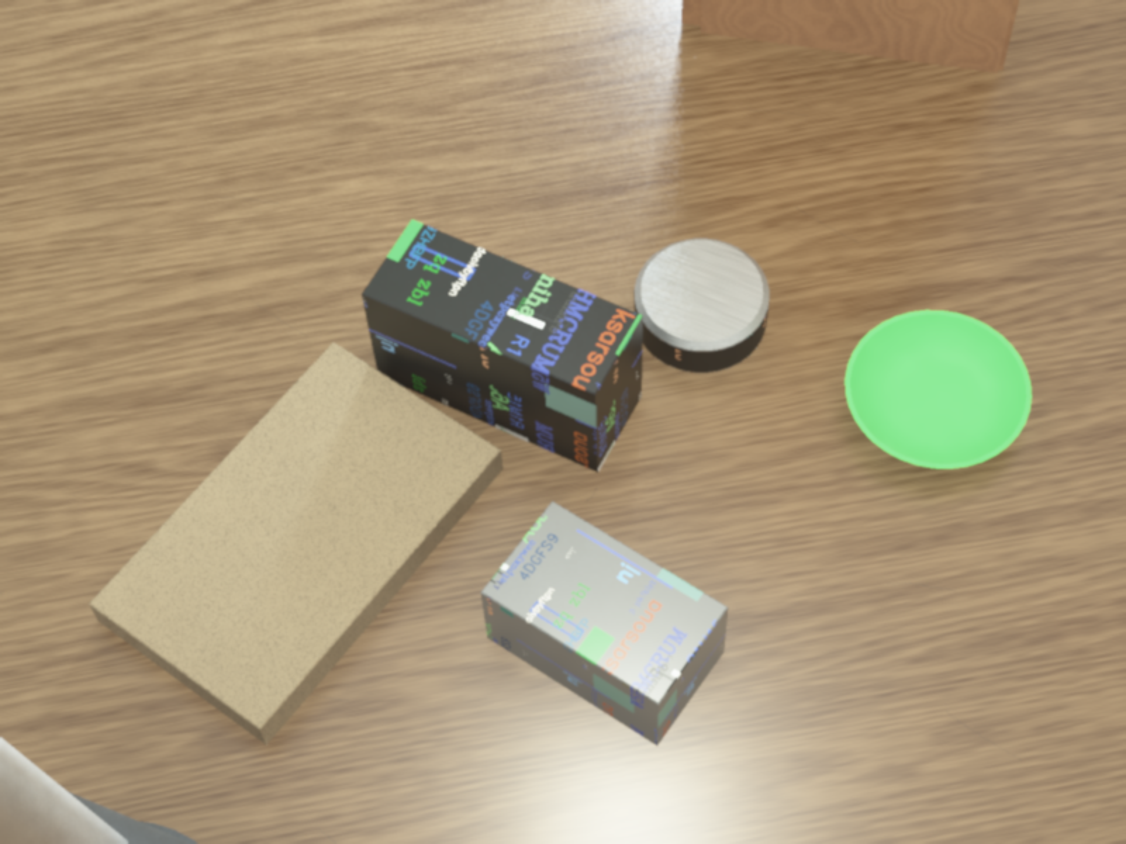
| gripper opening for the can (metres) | 0.08 |
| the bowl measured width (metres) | 0.11 |
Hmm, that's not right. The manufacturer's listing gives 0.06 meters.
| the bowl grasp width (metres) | 0.06 |
